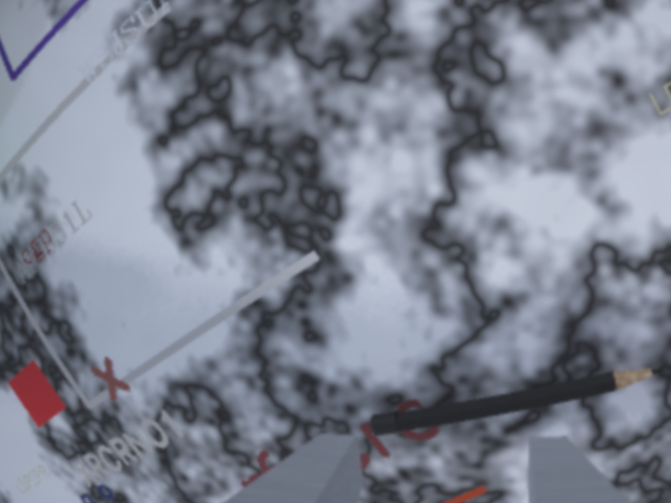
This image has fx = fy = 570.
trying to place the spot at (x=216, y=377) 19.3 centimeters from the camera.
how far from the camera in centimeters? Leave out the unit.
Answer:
24.1
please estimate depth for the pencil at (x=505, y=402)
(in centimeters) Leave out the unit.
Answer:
20.2
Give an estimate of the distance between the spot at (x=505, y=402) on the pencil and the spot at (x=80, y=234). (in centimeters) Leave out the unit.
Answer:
19.3
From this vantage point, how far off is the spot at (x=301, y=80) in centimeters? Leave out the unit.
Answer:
19.9
